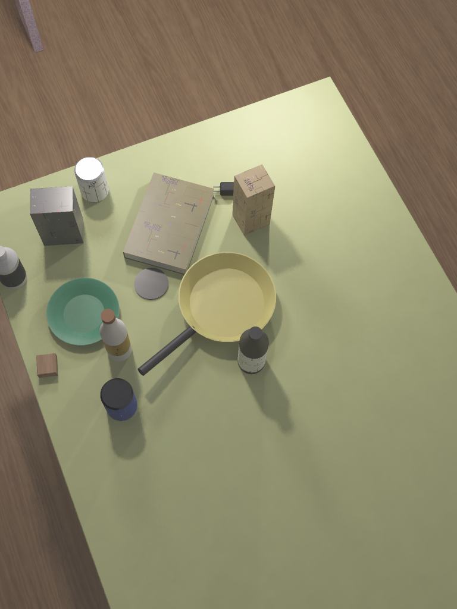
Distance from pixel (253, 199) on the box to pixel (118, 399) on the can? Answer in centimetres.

Taking depth into account, pixel (118, 399) on the can and pixel (253, 199) on the box are 57 centimetres apart.

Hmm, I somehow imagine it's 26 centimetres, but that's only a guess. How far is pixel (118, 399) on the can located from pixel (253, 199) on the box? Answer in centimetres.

Taking depth into account, pixel (118, 399) on the can and pixel (253, 199) on the box are 57 centimetres apart.

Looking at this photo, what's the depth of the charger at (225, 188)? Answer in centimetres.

The z-distance from the camera to the charger at (225, 188) is 204 centimetres.

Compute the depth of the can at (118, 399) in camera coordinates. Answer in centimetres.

The z-distance from the camera to the can at (118, 399) is 173 centimetres.

